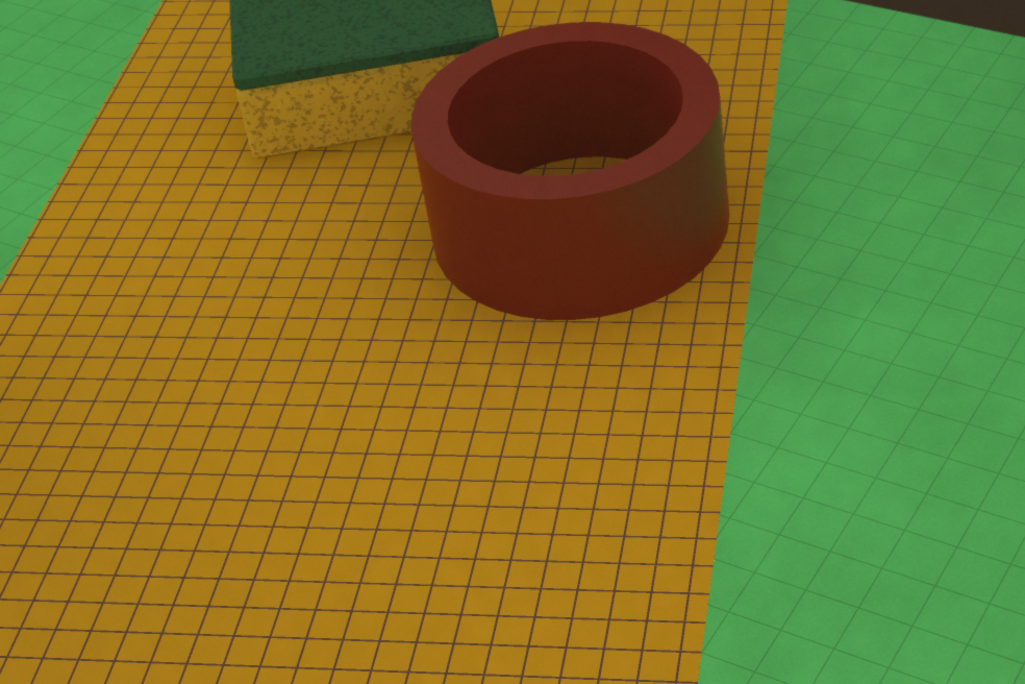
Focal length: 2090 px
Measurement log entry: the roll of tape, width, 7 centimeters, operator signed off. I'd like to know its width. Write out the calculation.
True span = 7.0 cm (from the question)
No estimate is needed, so the answer is 7.0 cm.
